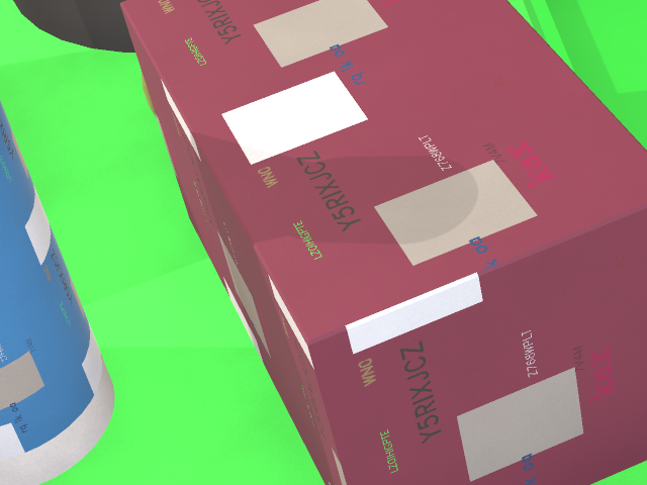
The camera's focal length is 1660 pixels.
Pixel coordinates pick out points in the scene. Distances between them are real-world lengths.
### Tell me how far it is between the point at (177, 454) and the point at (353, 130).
About 12.2 centimetres.

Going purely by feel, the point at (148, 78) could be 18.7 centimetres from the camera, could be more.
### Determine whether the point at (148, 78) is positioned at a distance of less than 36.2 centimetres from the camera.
No.

